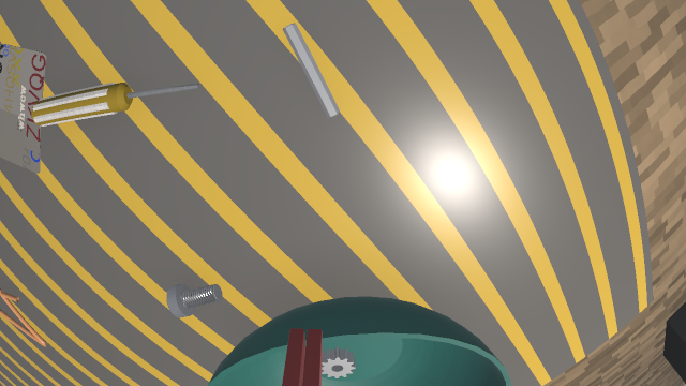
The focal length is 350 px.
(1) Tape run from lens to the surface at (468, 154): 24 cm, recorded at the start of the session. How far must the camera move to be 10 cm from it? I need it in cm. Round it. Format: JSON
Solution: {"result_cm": 14}
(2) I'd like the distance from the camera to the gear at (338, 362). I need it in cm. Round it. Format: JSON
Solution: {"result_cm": 29}
